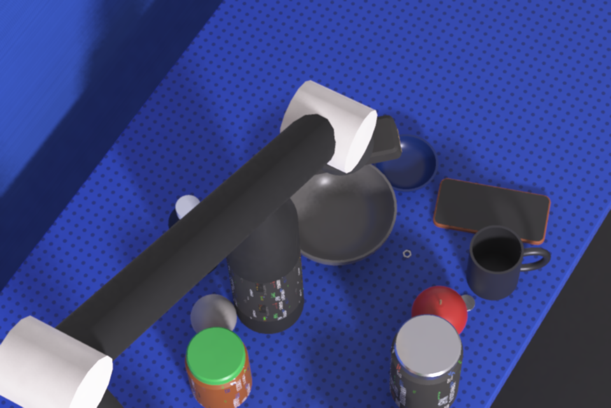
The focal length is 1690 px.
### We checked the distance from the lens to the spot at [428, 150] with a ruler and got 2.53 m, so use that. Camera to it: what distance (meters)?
It's 2.53 m away.

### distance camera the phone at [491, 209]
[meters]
It's 2.49 m away.

